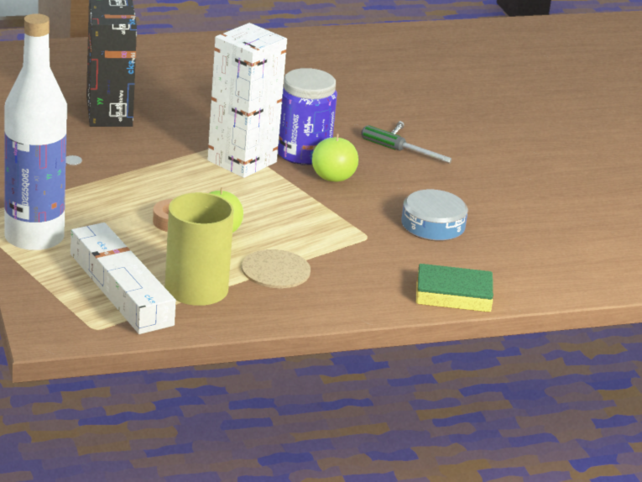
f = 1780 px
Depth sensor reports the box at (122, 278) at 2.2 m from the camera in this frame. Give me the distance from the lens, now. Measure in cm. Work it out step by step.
Distance from the camera = 220.0 cm (your figure)
So the depth is 220.0 cm.
